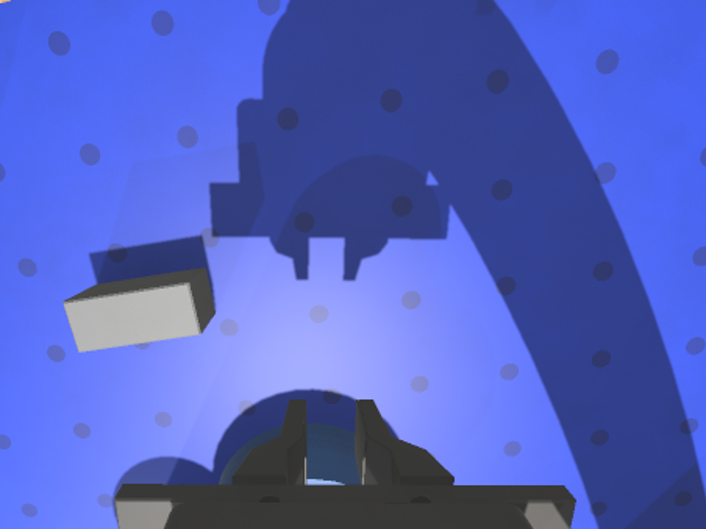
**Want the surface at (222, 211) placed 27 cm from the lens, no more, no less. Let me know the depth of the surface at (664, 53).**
about 22.2 cm

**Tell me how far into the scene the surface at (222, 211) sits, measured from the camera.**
about 21.5 cm

